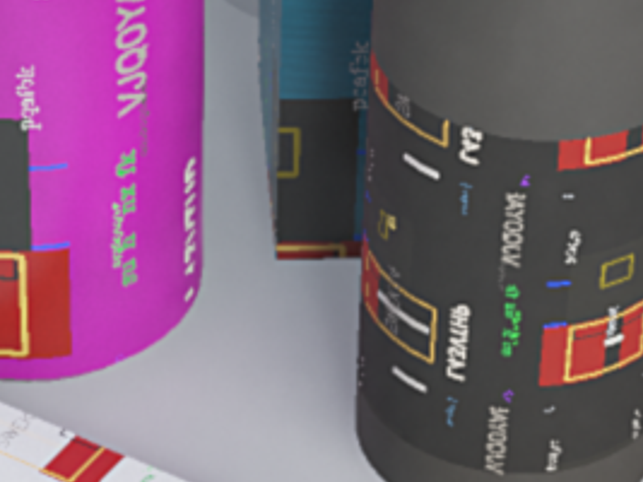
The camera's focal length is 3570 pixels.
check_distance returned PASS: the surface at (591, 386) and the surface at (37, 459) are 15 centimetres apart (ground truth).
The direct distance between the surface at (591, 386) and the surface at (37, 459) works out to 15 centimetres.
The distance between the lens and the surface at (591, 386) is 94.6 centimetres.
